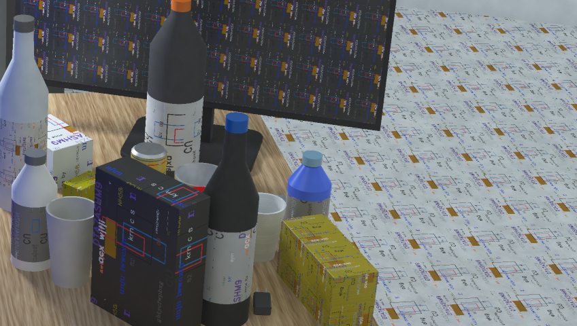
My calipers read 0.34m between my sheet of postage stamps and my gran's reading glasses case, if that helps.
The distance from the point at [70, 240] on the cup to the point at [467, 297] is 1.94m.
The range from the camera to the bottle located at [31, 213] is 2.22m.
